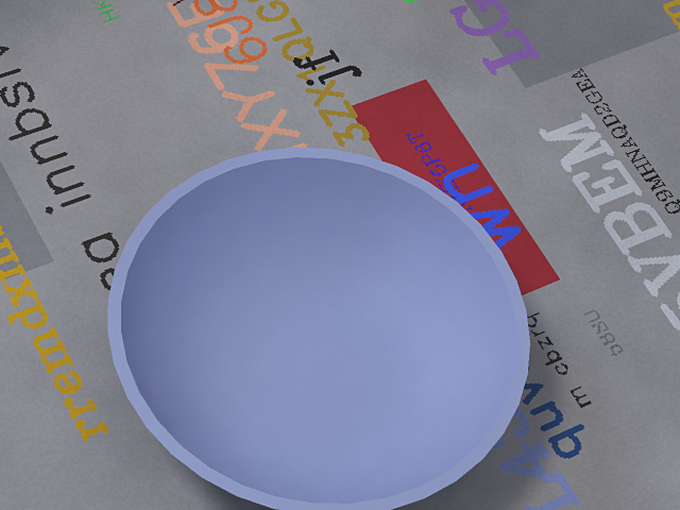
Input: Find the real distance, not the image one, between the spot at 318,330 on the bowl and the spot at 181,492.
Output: ~54 millimetres
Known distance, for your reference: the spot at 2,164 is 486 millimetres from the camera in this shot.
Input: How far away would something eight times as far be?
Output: 3888 millimetres
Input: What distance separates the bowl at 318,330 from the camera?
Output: ~468 millimetres
